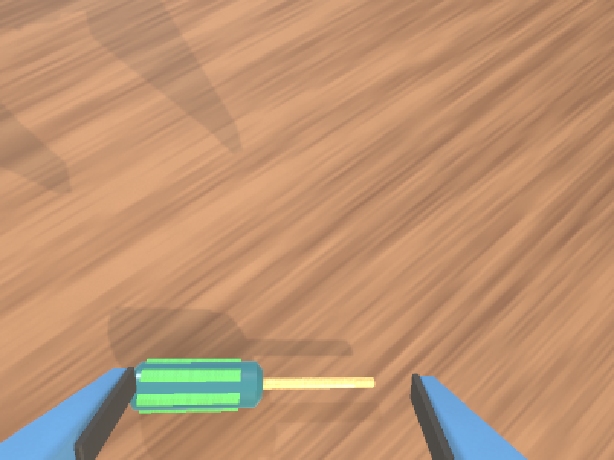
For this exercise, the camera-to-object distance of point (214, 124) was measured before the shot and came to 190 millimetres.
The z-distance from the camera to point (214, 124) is 190 millimetres.
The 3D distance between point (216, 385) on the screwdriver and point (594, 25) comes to 335 millimetres.
